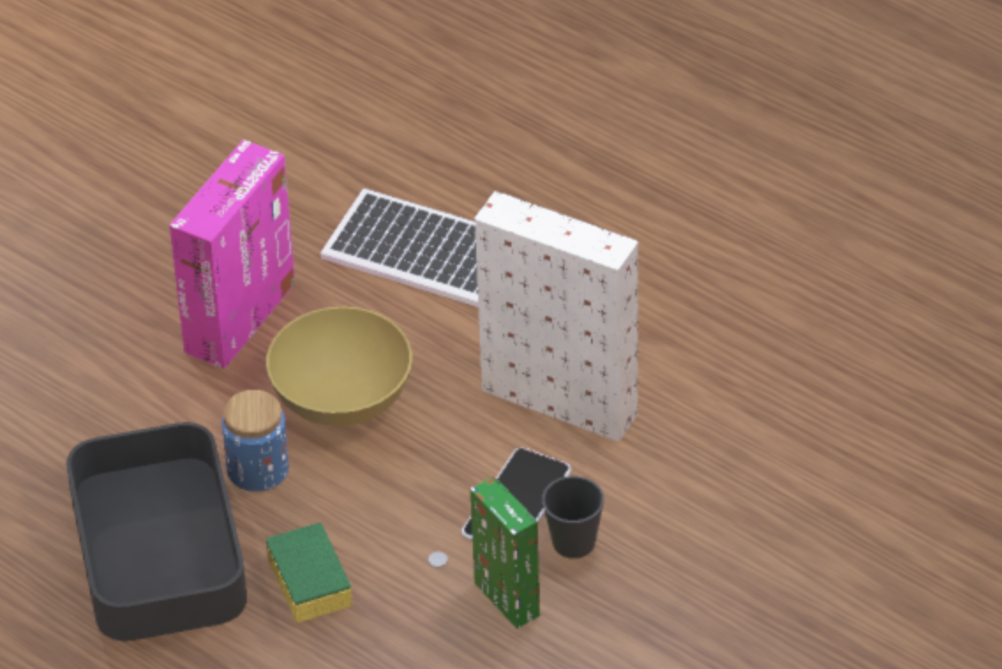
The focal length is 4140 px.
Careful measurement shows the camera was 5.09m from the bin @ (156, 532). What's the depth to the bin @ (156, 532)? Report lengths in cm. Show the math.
Depth ≈ 509.0 cm (given)
So the depth is 509.0 cm.
